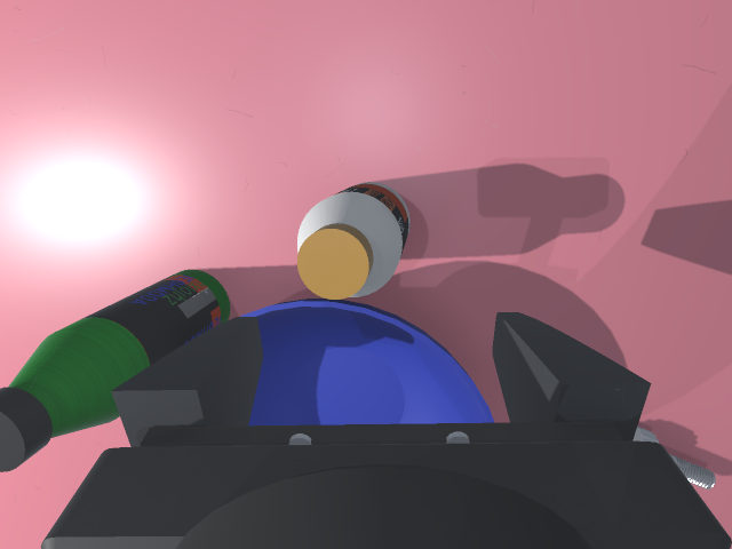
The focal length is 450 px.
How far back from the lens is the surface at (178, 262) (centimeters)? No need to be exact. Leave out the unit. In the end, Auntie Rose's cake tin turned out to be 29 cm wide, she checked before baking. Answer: 32
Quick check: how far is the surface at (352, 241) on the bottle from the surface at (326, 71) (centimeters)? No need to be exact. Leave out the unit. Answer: 14
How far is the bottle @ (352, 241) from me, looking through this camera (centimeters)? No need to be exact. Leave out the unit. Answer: 18
